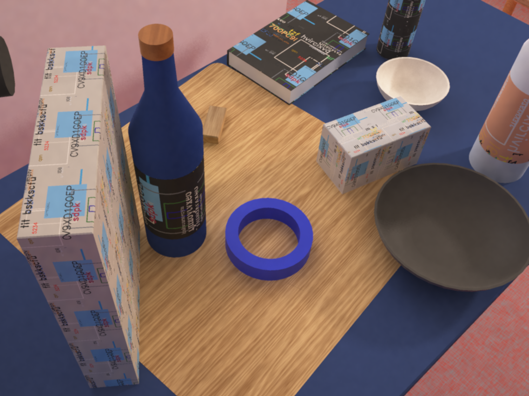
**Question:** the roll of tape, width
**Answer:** roughly 106 mm

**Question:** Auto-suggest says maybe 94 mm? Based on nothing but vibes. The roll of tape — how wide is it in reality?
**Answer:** roughly 106 mm

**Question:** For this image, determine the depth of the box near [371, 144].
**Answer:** roughly 742 mm

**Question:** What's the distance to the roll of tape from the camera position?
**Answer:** roughly 688 mm

